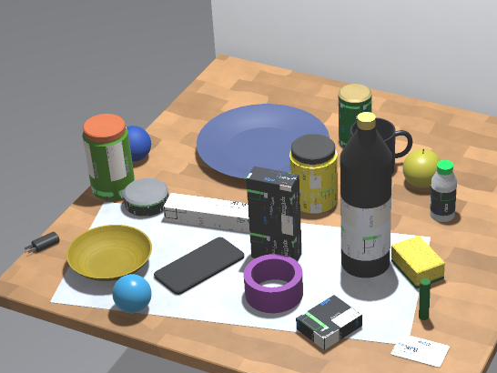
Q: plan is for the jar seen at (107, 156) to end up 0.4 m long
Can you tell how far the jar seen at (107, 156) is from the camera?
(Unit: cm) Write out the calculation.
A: Physical size ≈ 16.2 cm
Edges: (102, 115), (116, 199)
Size in pixels = sqrt((116 - 102)^2 + (199 - 115)^2) = 85 px
Focal length ≈ 1270 px
Depth = focal length * physical size / size in pixels = 1270 * 16.2 / 85 = 242.0 cm
